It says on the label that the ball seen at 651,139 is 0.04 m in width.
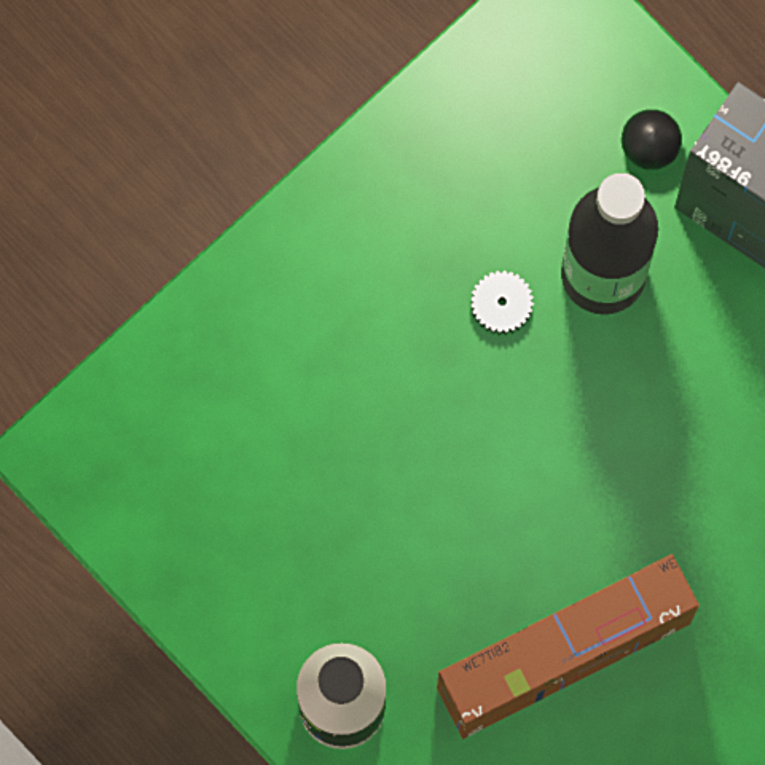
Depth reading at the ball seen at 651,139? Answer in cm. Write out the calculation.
Physical span ≈ 4.0 cm (as stated)
Endpoints: (630, 160), (672, 118)
Span in the image = √((672 - 630)² + (160 - 118)²) = 59 px
Focal length ≈ 4550 px
Depth = focal length · physical span / span in the image = 4550 · 4.0 / 59 = 308.5 cm
